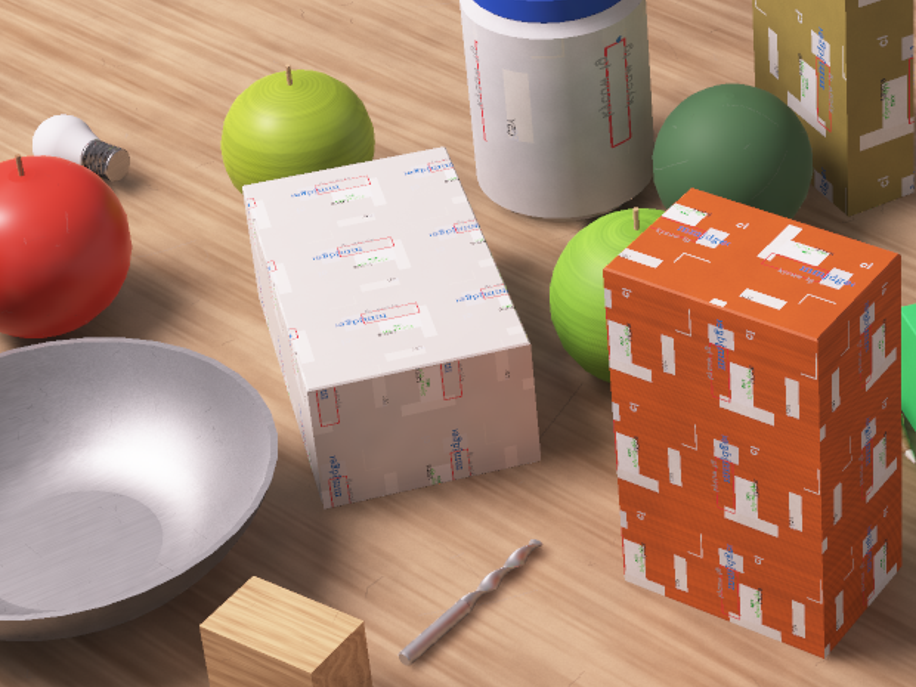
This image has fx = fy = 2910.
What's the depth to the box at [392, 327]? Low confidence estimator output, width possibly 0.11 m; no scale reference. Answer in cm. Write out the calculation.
Physical span ≈ 10.0 cm
Edge pixels: (275, 349), (509, 297)
Span in the image = sqrt((509 - 275)^2 + (349 - 297)^2) = 240 px
Depth = focal length * physical span / span in the image = 2910 * 10.0 / 240 = 121.2 cm
